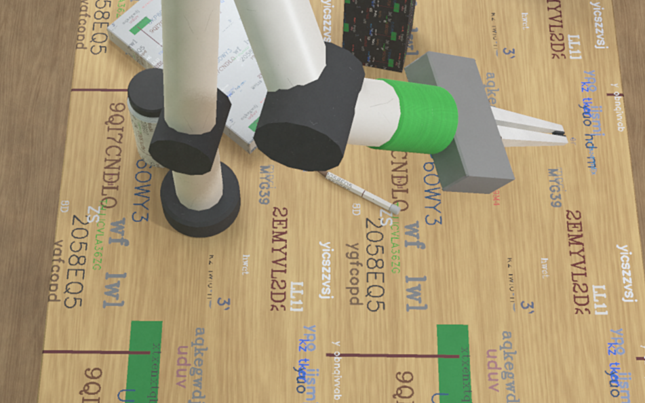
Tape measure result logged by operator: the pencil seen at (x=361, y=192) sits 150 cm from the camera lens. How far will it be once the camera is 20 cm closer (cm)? 130 cm
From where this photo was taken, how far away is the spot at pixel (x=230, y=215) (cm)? 146 cm
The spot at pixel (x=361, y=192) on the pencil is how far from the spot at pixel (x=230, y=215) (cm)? 15 cm
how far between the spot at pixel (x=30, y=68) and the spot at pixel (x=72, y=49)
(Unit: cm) 9 cm
